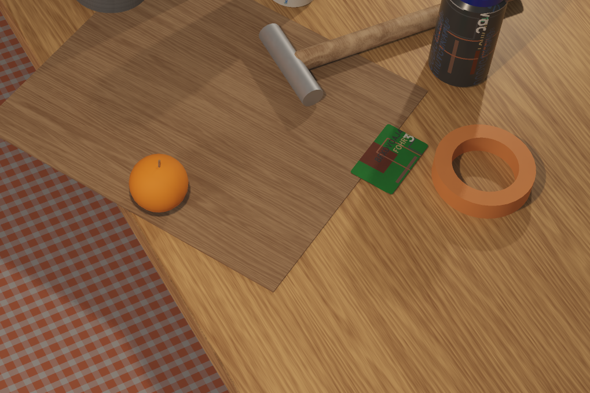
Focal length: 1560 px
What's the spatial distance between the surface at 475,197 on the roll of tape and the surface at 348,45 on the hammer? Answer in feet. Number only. 0.8
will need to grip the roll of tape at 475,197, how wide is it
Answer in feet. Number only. 0.4
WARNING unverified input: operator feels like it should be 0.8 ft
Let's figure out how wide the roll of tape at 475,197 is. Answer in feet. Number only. 0.4
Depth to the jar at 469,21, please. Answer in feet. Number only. 5.7
